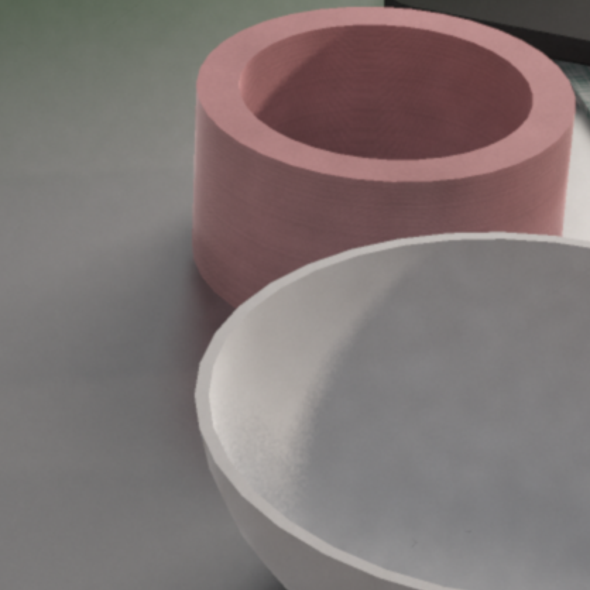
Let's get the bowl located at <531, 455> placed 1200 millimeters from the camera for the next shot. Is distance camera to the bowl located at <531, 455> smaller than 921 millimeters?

Yep.

